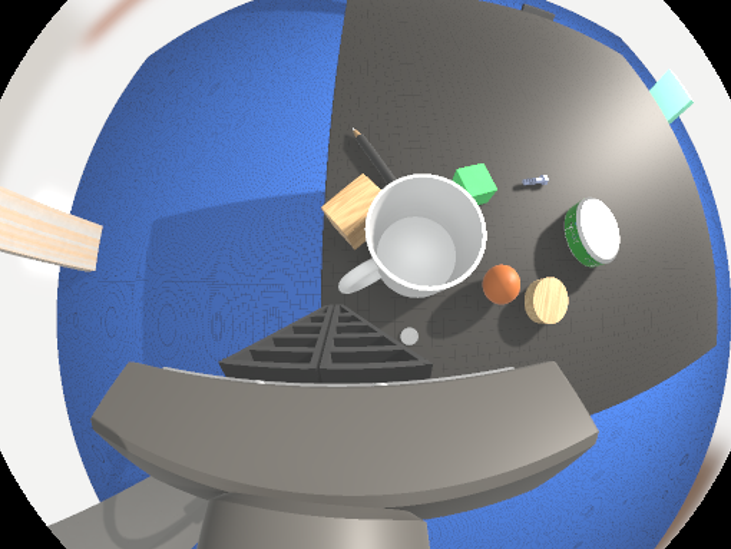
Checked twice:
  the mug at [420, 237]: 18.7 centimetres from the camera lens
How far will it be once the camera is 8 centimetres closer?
10.7 centimetres
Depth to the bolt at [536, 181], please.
17.9 centimetres
